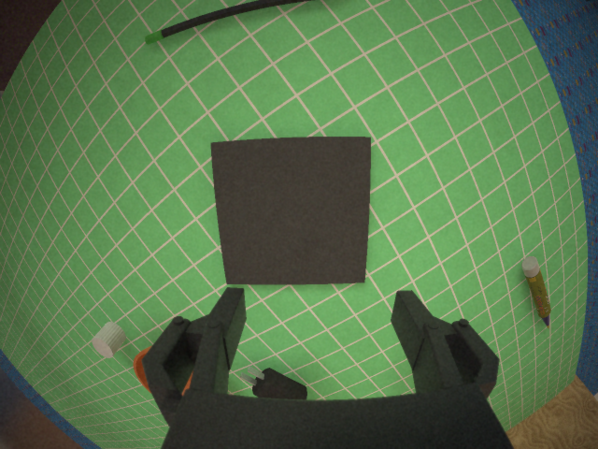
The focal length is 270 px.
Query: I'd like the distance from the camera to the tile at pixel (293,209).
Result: The distance from the camera to the tile at pixel (293,209) is 180 millimeters.
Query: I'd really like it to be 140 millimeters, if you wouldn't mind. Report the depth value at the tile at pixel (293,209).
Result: Relative to the camera, the tile at pixel (293,209) sits at a depth of 180 millimeters.
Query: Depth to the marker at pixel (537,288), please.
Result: The range from the camera to the marker at pixel (537,288) is 185 millimeters.
